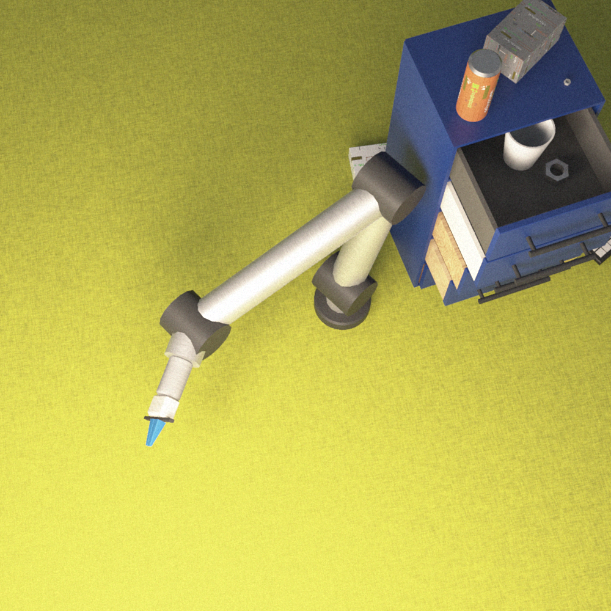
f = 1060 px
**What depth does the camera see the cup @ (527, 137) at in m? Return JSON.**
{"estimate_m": 1.85}

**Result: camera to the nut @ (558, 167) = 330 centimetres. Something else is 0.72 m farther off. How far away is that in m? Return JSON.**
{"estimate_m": 4.02}

